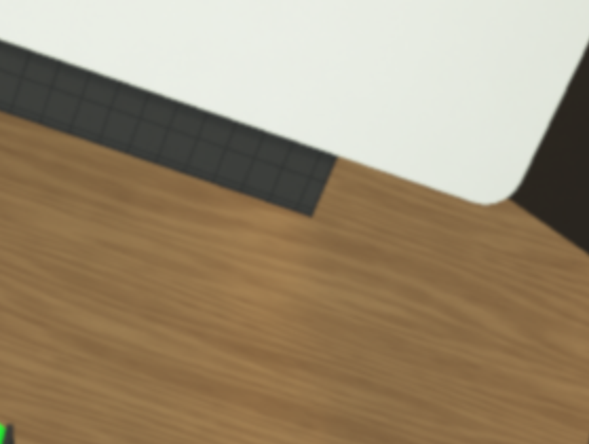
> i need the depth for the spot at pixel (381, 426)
1.398 m.
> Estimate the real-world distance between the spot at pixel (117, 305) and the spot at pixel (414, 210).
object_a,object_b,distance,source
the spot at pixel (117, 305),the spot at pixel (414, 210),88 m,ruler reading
That 88 m doesn't fit this picture. I'd estimate 0.477 m.
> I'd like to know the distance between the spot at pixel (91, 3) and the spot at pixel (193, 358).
1.096 m.
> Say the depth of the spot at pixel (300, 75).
0.257 m.
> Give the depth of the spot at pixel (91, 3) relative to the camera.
0.236 m.
